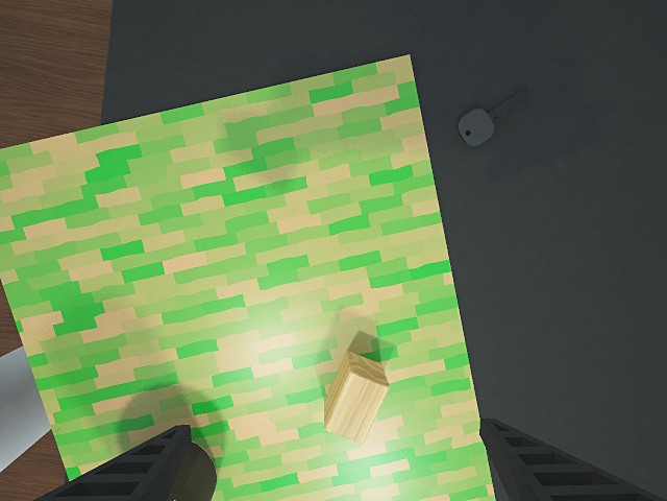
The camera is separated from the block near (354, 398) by 273 mm.
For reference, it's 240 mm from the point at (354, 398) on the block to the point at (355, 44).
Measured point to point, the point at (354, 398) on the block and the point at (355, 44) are 240 mm apart.
